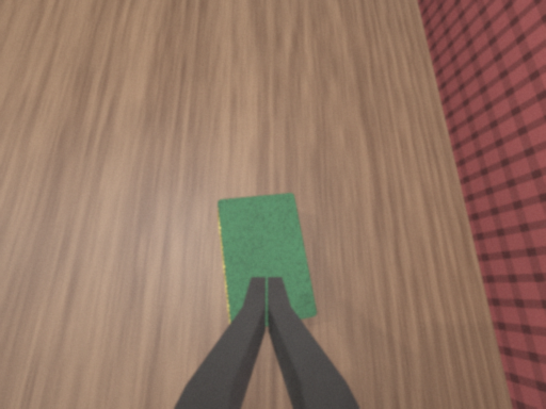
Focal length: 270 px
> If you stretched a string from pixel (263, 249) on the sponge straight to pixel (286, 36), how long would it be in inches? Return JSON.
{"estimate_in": 9.7}
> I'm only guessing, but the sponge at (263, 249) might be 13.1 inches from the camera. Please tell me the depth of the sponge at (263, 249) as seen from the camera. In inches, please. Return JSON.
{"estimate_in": 7}
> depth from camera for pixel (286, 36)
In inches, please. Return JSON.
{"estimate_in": 11.5}
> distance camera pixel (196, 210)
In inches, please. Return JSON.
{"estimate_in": 8.5}
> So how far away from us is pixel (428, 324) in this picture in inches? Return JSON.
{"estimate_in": 8.9}
